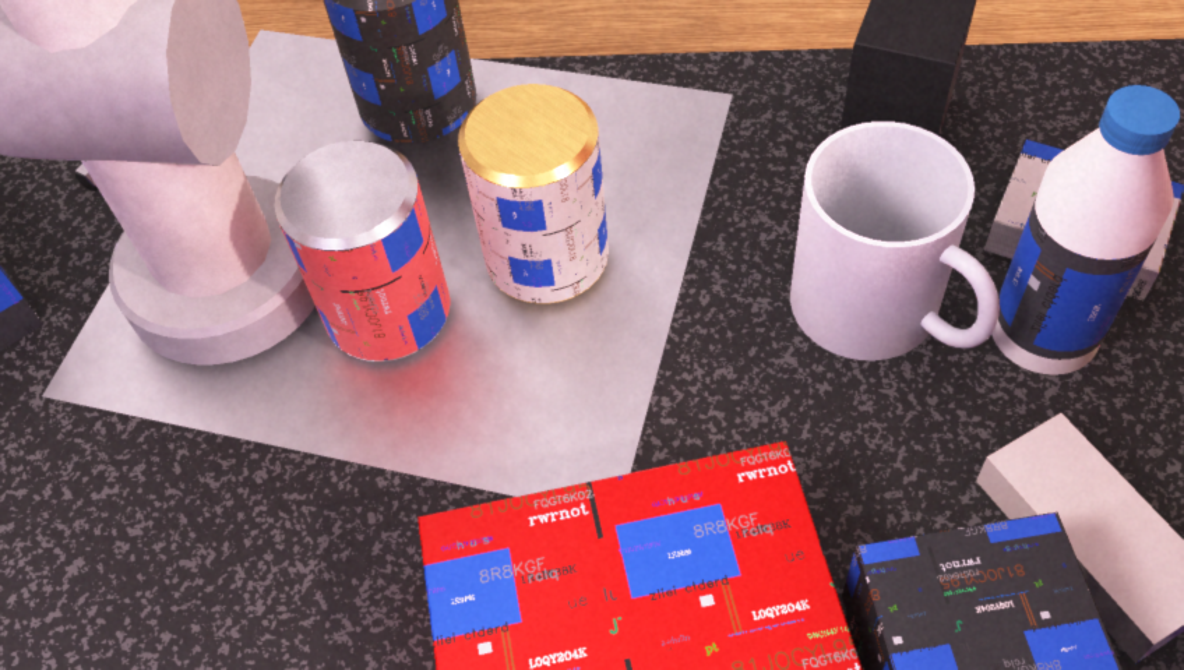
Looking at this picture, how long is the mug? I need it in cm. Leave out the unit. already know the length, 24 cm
24

